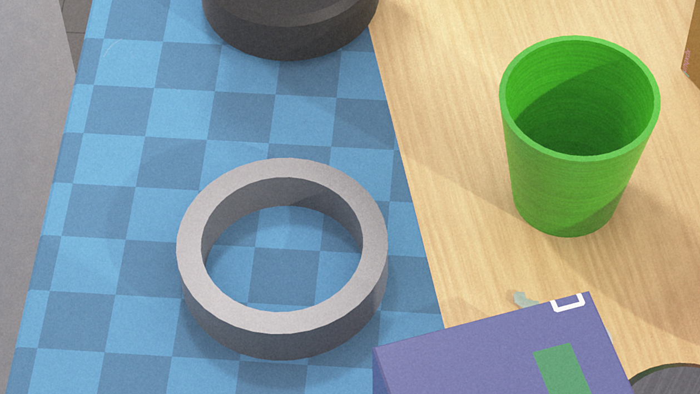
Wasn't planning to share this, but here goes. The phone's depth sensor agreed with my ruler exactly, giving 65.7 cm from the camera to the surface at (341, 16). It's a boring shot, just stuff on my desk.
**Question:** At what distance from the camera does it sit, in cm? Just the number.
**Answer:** 65.7

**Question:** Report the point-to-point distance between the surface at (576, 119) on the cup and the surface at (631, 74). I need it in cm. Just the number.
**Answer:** 3.6

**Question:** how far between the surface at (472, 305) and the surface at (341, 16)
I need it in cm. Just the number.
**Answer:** 12.8

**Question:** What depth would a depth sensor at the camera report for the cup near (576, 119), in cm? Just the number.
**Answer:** 62.8

